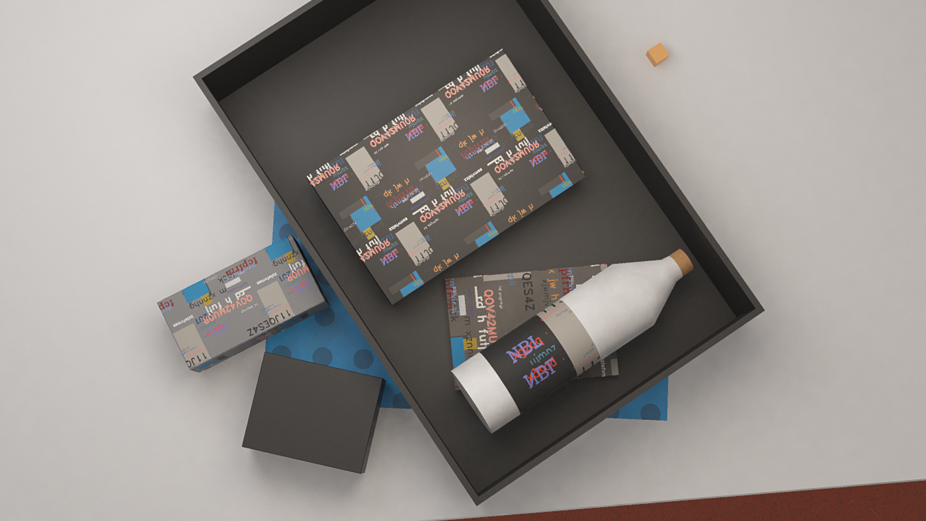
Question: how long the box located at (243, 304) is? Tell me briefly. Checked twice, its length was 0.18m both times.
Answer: Using the given value, 0.18m.

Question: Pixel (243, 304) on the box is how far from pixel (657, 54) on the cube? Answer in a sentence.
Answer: It comes to 0.59m.

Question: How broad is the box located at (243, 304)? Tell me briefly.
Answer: 0.1m wide.

